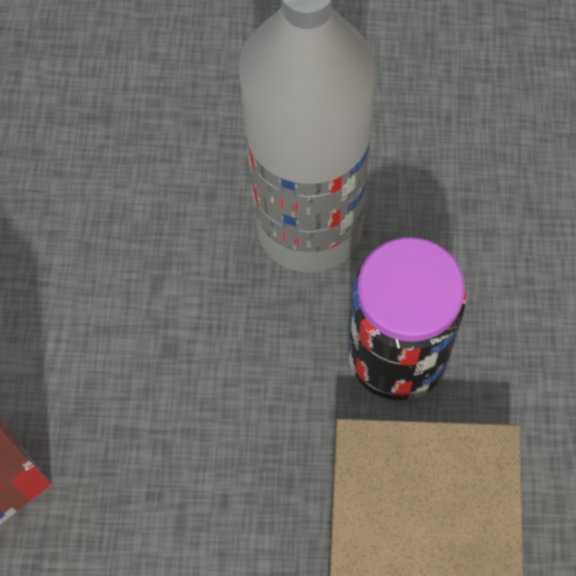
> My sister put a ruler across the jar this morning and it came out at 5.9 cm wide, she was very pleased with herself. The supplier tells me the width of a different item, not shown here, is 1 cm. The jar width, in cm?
5.9 cm
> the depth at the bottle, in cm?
~57 cm
